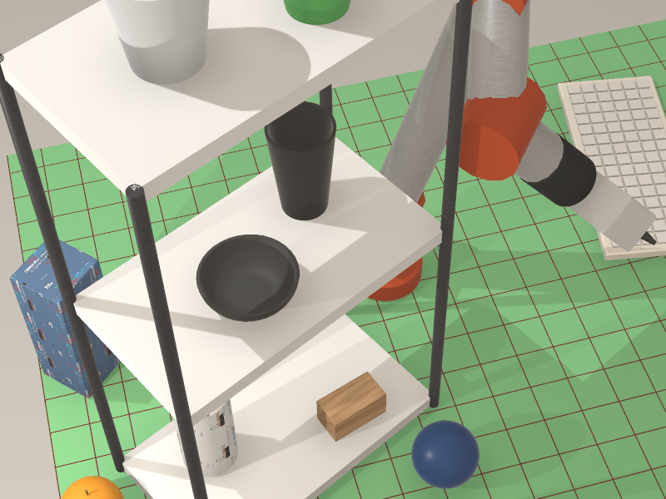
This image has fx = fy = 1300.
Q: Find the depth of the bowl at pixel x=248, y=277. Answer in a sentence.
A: The camera depth at the bowl at pixel x=248, y=277 is 1.201 meters.
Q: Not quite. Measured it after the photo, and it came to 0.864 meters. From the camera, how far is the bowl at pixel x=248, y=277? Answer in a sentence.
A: The bowl at pixel x=248, y=277 is at a depth of 0.864 meters.
